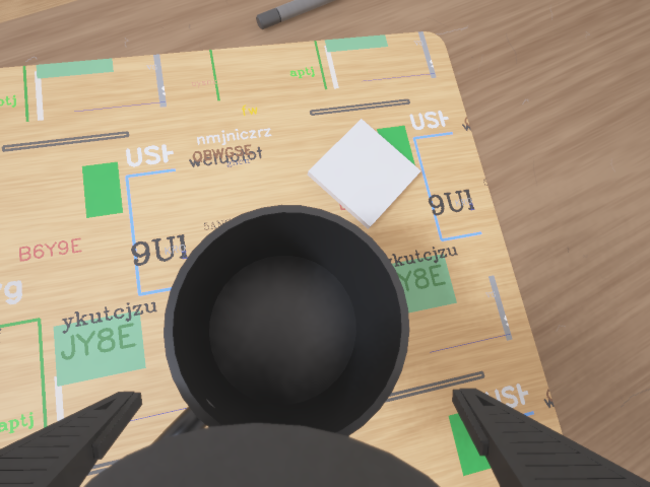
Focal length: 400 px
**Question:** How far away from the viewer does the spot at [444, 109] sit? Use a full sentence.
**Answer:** The depth at the spot at [444, 109] is 27.4 centimetres.

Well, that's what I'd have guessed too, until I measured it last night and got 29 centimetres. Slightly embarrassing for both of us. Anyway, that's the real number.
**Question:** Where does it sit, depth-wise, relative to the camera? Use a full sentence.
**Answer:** Relative to the camera, the spot at [444, 109] sits at a depth of 29 centimetres.

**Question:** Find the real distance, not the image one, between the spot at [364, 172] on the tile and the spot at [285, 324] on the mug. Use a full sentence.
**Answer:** The vector from the spot at [364, 172] on the tile to the spot at [285, 324] on the mug has a length of 10.9 centimetres.

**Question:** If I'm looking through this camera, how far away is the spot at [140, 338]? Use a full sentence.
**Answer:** In camera coordinates, the spot at [140, 338] has a depth of 23 centimetres.

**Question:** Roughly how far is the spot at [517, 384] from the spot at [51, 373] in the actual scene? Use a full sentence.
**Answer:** A string stretched from the spot at [517, 384] to the spot at [51, 373] would measure 27.1 centimetres.

